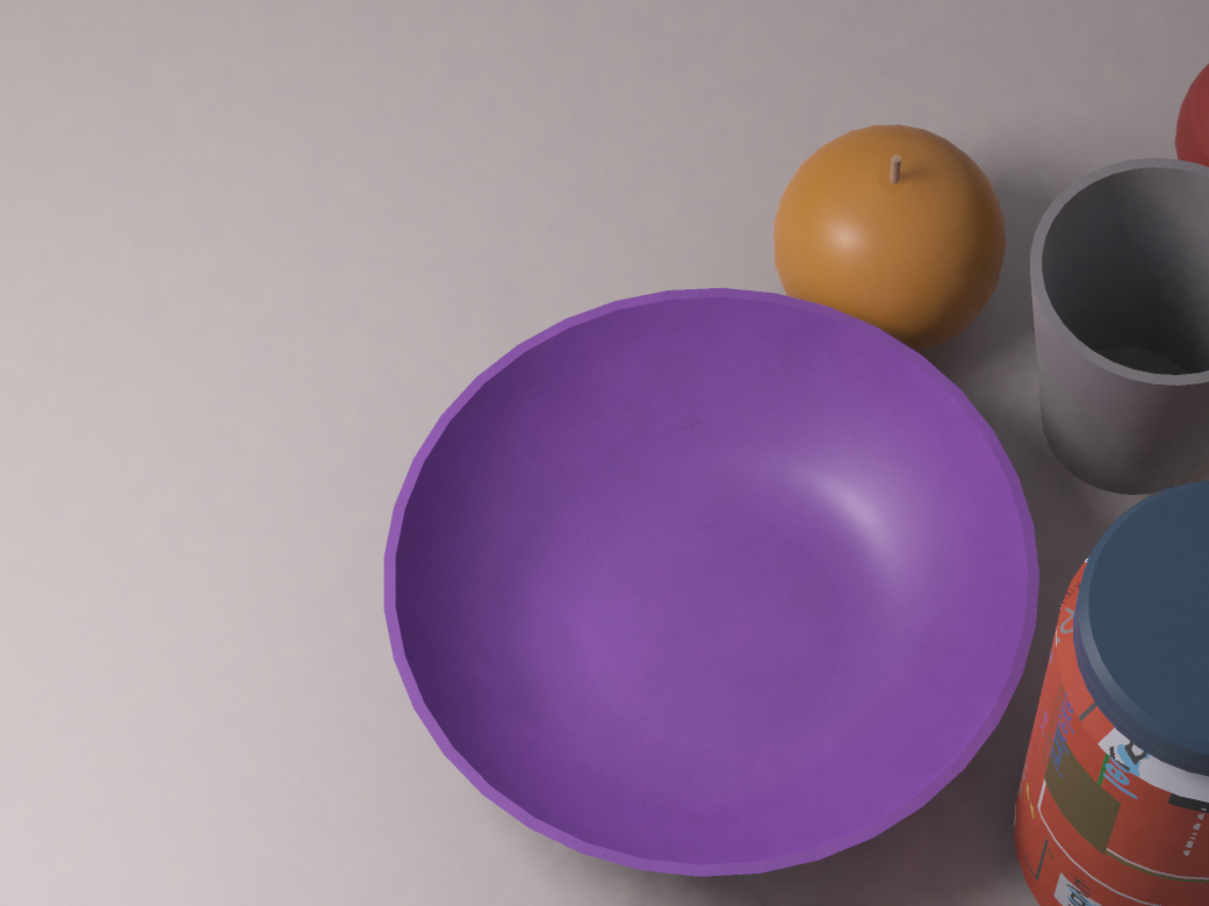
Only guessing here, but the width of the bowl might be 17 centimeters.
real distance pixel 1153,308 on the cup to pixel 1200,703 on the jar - 20.6 centimeters
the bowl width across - 16.8 centimeters
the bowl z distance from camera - 75.8 centimeters
